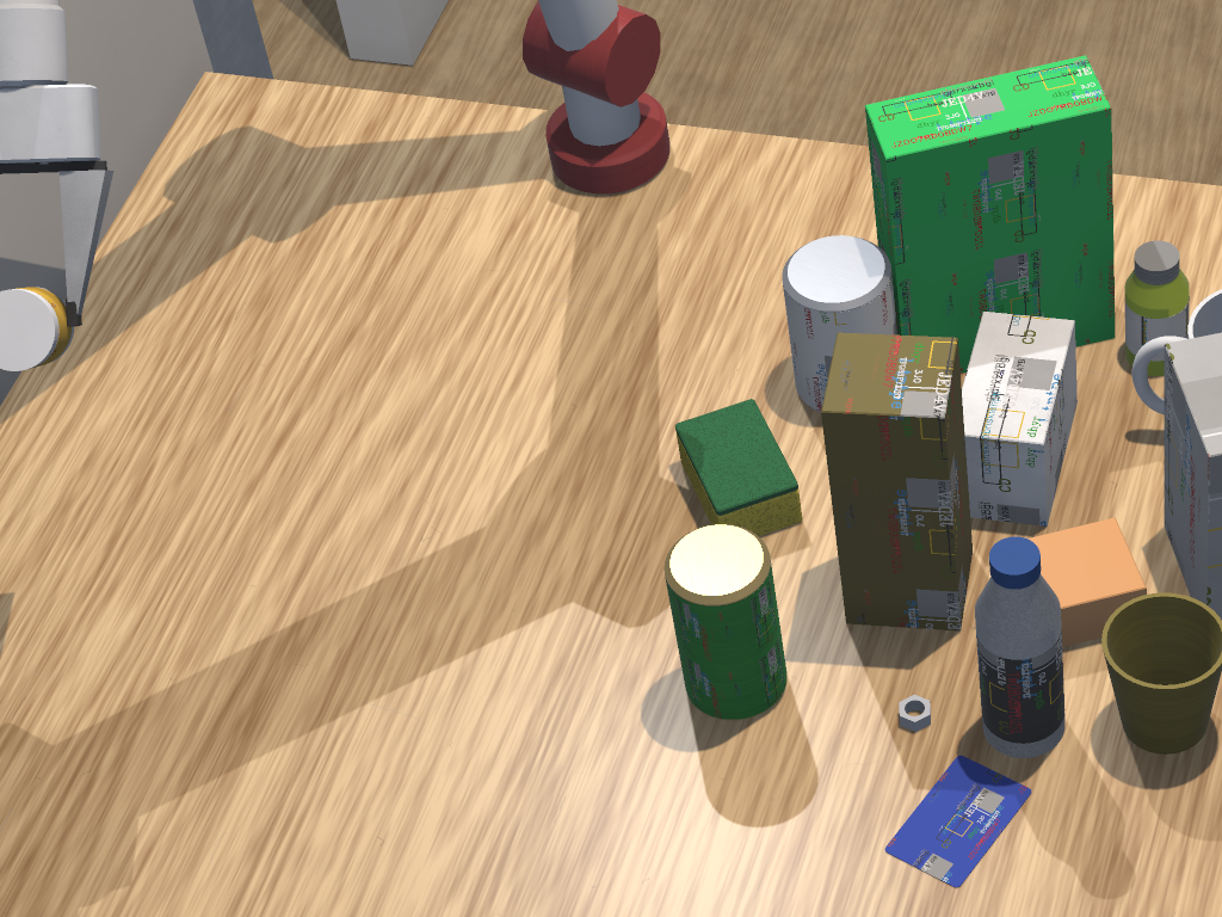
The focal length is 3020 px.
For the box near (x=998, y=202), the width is 0.16 metres.
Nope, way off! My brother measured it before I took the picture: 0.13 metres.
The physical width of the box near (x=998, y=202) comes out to 0.13 metres.
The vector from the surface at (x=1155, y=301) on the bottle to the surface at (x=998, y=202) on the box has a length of 0.11 metres.
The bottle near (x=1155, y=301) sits 1.66 metres from the camera.
